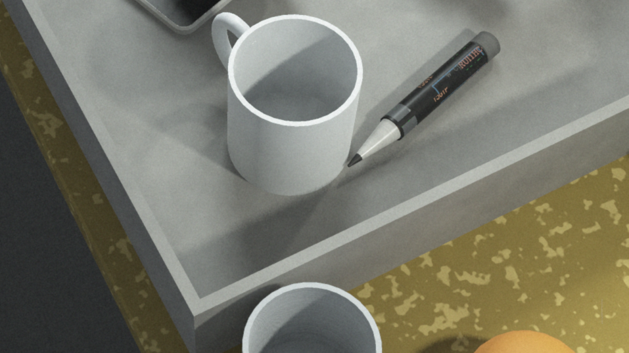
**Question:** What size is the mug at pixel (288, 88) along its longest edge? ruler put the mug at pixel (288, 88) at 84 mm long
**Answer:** 84 mm end to end.

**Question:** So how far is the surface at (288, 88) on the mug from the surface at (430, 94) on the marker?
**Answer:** 68 mm

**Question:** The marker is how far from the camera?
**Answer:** 581 mm from the camera.

